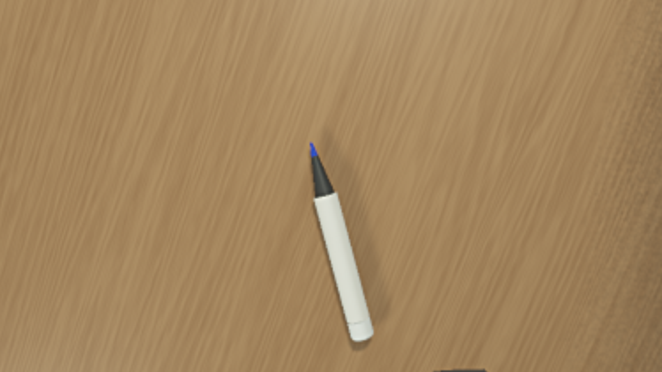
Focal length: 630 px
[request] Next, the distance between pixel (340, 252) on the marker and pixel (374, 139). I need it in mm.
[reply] 56
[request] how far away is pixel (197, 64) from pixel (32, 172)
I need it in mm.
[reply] 96
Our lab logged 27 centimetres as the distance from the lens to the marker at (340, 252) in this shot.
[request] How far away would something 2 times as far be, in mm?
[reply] 540
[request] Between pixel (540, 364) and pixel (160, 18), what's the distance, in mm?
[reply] 229
